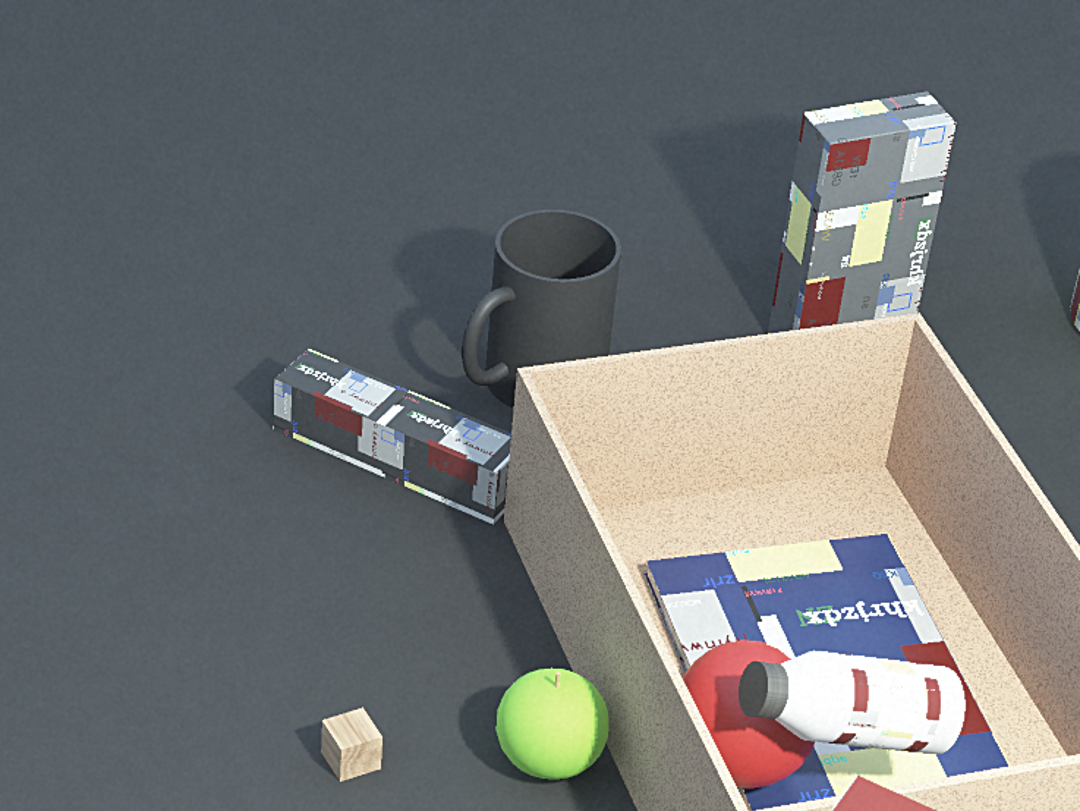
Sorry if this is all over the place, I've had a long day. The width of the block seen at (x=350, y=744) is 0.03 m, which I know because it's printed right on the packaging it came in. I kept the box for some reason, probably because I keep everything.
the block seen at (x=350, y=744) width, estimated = 0.03 m.
